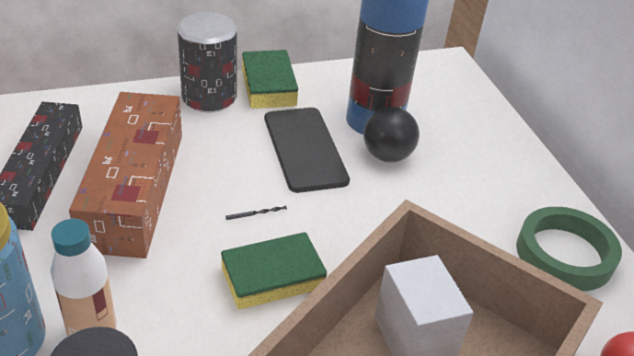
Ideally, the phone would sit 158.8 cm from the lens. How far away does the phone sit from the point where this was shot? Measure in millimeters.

~859 mm

